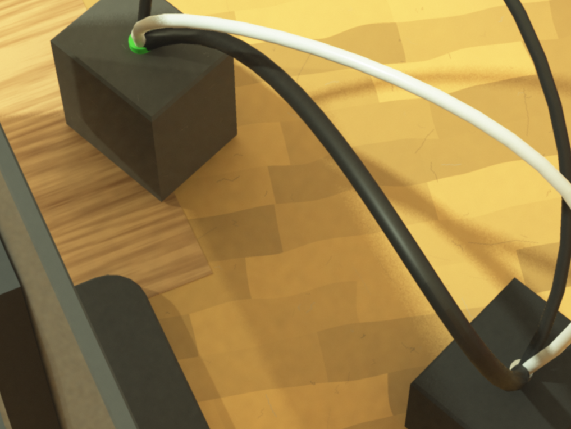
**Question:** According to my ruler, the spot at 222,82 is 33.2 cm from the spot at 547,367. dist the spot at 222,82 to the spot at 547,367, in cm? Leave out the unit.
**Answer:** 33.2

